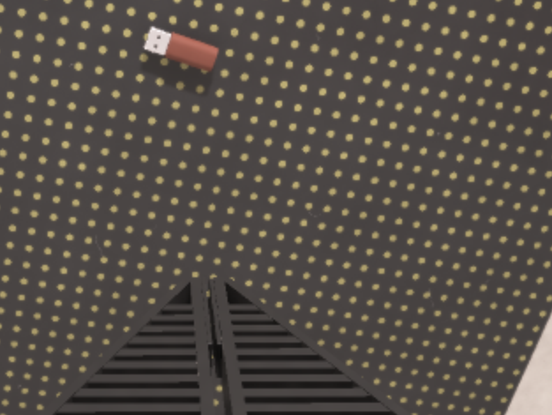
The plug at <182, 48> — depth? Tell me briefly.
I'd say 17.2 inches.
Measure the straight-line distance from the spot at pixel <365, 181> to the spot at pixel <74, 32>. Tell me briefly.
7.7 inches or so.
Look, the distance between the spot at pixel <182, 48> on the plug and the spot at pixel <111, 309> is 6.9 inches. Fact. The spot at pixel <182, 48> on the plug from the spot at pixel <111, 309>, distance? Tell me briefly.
6.9 inches
